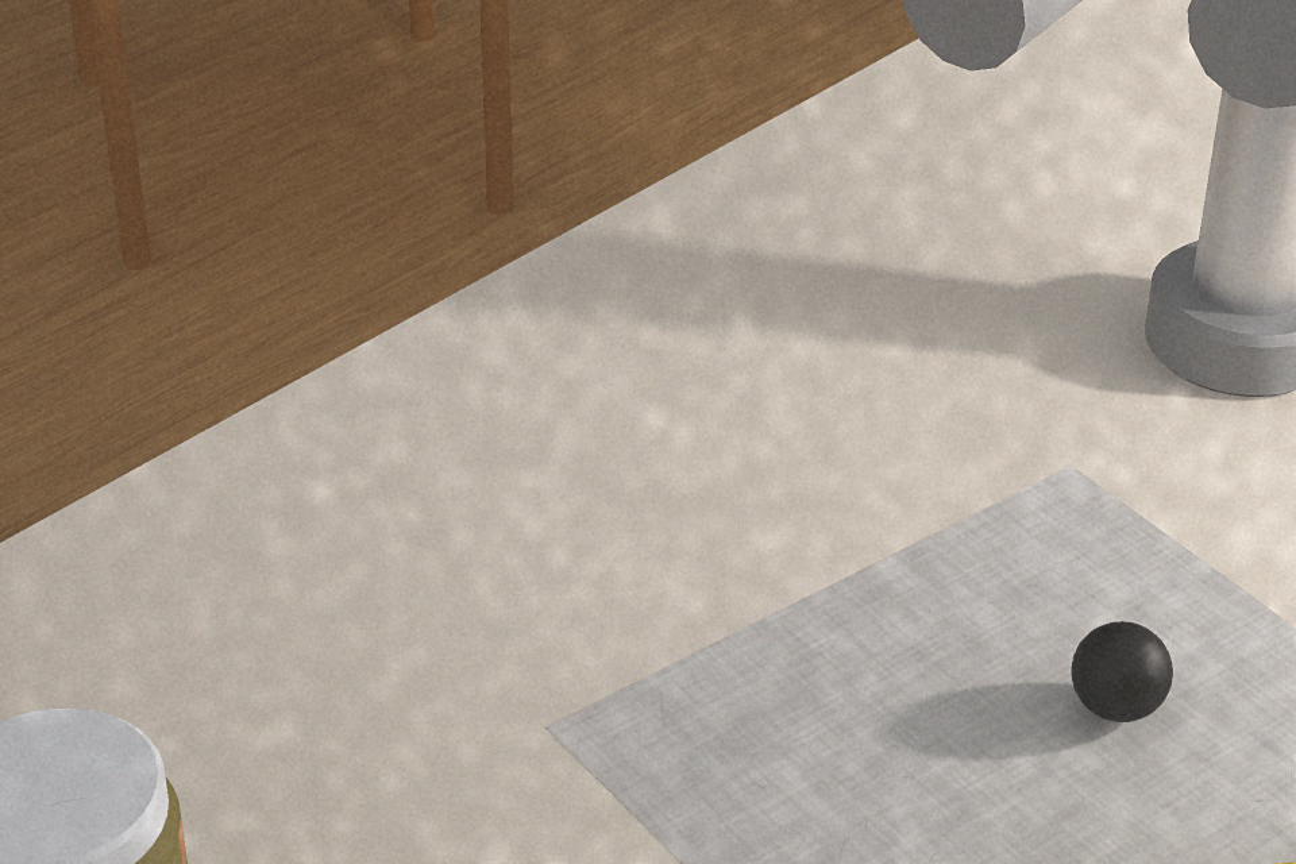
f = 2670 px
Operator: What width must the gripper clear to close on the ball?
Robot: 3.9cm
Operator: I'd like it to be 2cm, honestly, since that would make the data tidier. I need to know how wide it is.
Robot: It's about 3.9cm across.
